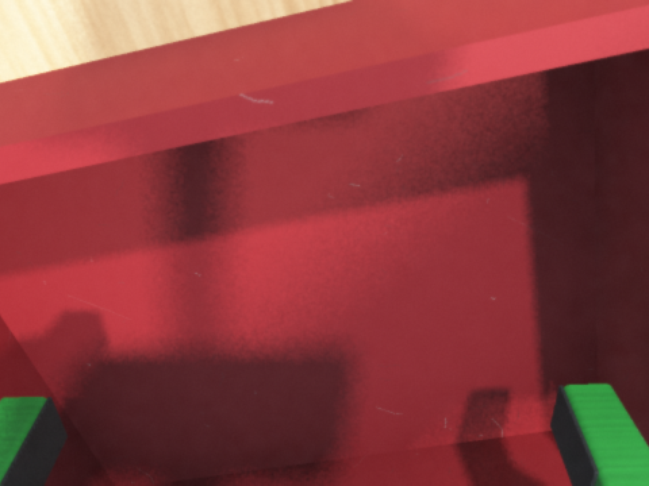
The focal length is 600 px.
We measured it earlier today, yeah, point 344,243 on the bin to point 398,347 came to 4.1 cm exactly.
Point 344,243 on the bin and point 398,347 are 4.1 cm apart.
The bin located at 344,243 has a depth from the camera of 16.4 cm.
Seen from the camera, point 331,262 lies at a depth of 16.8 cm.
